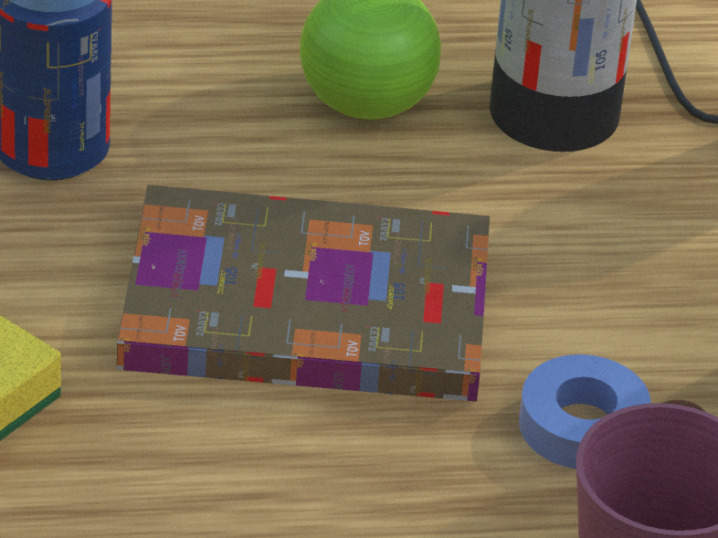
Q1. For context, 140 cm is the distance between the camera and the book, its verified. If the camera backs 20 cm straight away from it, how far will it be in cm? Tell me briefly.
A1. Going by the figure you gave, it's 160 cm.

